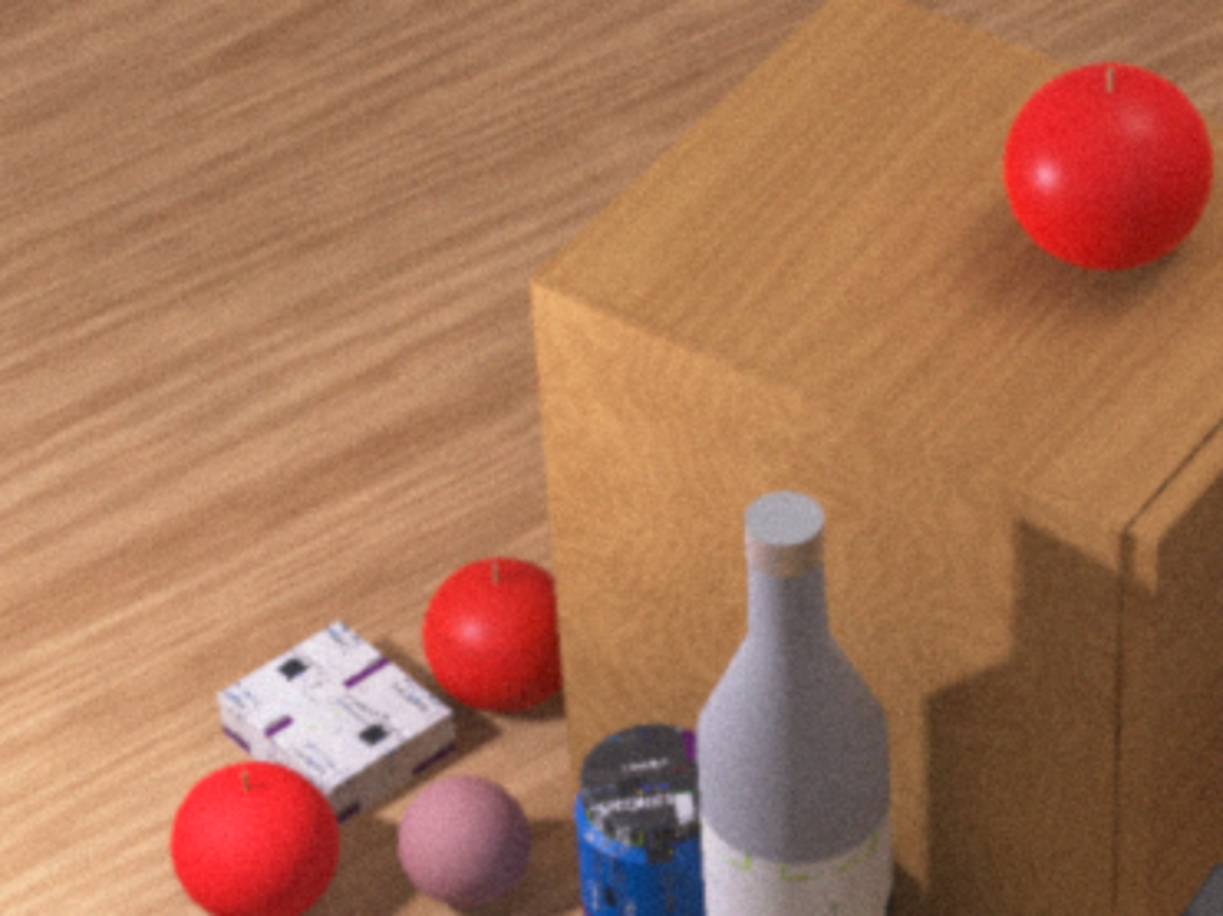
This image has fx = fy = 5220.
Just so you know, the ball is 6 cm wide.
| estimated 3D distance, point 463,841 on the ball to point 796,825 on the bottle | 24 cm |
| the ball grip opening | 6 cm |
